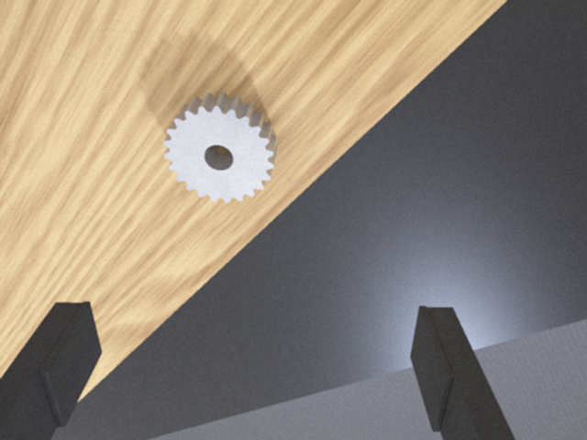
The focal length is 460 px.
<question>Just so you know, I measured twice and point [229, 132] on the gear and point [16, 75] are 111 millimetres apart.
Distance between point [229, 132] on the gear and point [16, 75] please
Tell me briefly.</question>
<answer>Straight line: 111 millimetres.</answer>
